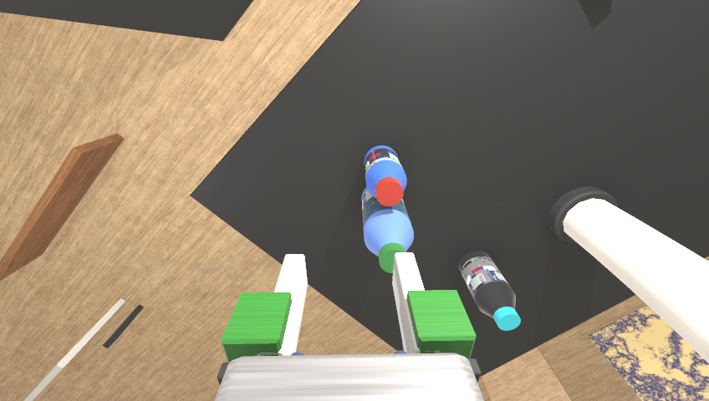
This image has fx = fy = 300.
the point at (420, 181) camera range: 43.3 cm
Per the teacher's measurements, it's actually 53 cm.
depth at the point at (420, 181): 53 cm
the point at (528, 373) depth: 216.9 cm
